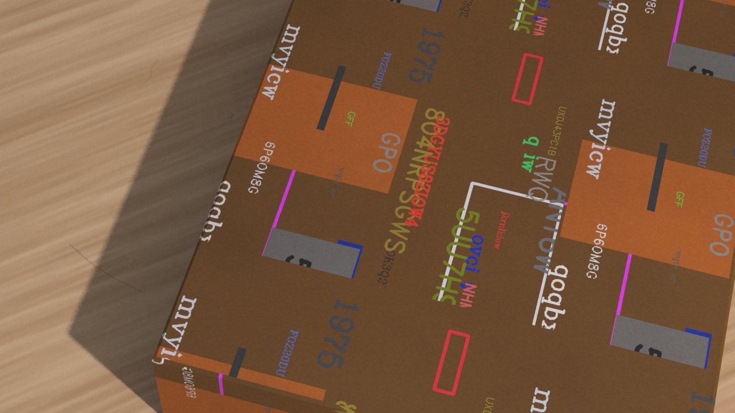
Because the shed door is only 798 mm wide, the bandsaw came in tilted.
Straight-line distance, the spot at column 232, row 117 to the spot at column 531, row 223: 98 mm.
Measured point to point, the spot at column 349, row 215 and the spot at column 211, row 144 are 66 mm apart.
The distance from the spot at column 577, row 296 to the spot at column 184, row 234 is 108 mm.
